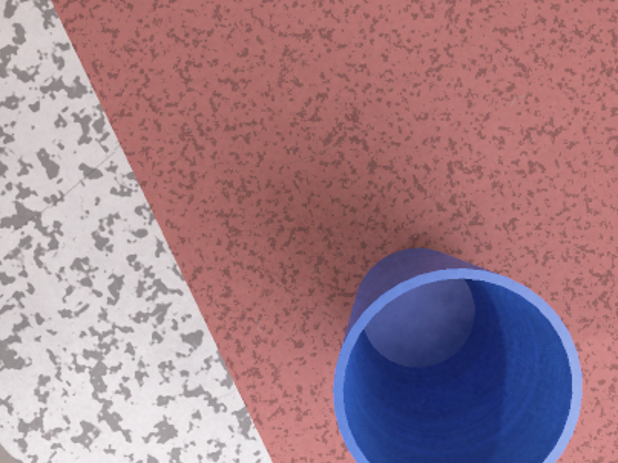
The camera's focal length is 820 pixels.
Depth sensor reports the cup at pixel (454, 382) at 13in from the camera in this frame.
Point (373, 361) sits 13.2in from the camera.
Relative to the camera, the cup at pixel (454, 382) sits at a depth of 13in.
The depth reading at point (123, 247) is 13.7in.
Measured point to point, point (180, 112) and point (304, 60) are 2.2in apart.
